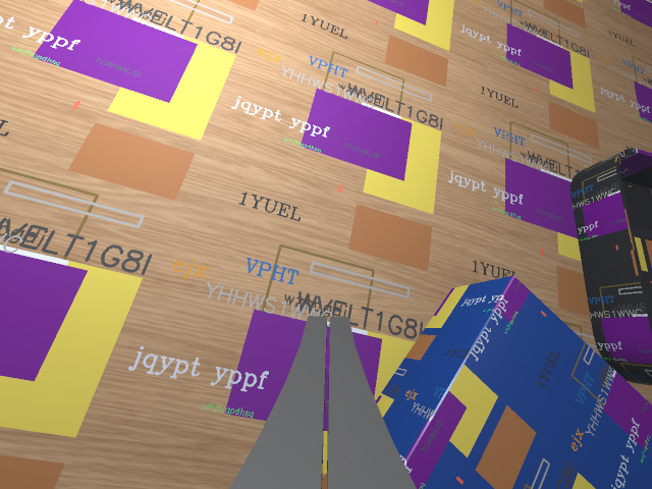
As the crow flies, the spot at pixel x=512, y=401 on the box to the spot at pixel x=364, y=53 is 359 mm.
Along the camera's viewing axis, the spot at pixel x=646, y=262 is 348 mm out.
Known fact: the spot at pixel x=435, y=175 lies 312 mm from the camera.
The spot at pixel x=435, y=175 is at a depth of 312 mm.
